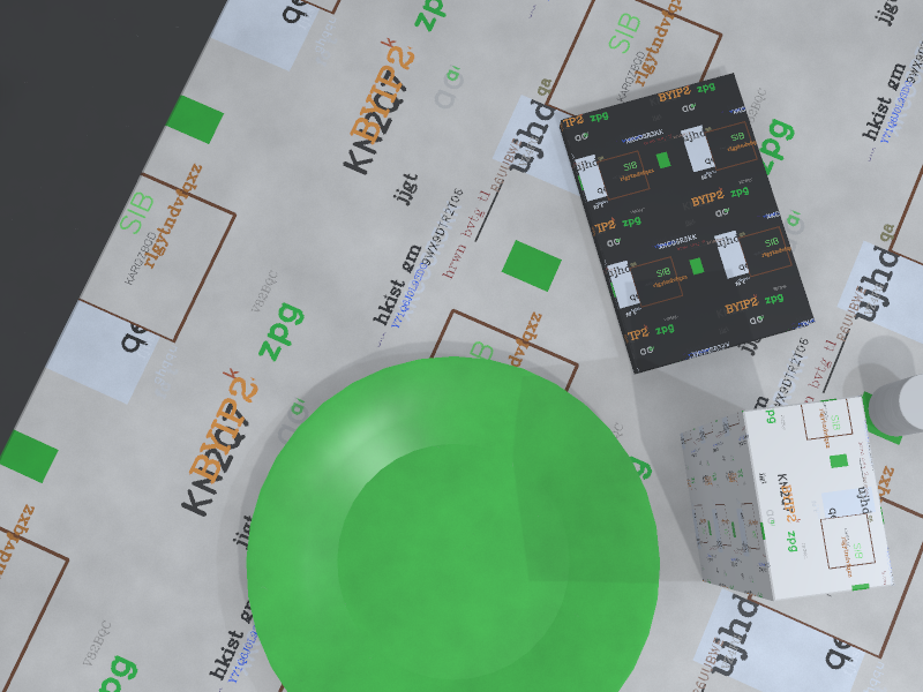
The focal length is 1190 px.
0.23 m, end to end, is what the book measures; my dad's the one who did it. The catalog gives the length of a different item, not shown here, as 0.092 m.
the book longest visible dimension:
0.23 m.
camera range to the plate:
0.99 m.
